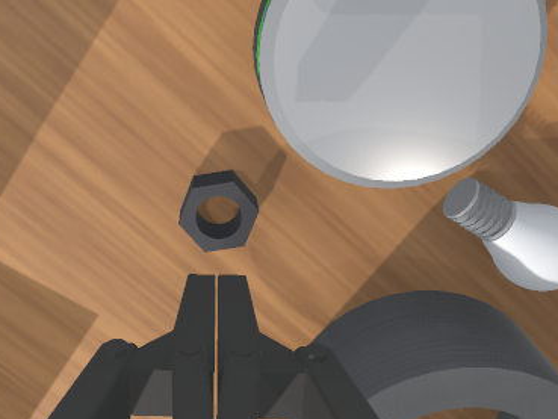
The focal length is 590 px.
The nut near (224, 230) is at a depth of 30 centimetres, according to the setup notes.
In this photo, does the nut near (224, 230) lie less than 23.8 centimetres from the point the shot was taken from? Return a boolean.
False
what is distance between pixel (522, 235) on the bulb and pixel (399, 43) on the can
About 11.3 centimetres.
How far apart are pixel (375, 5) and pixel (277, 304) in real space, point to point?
About 17 centimetres.
